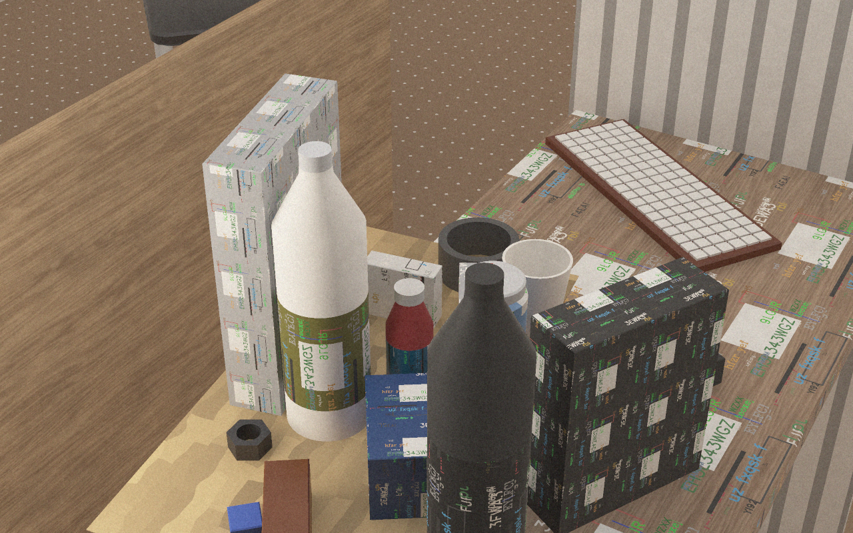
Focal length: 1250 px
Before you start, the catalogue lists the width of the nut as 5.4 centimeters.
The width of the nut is 5.4 centimeters.
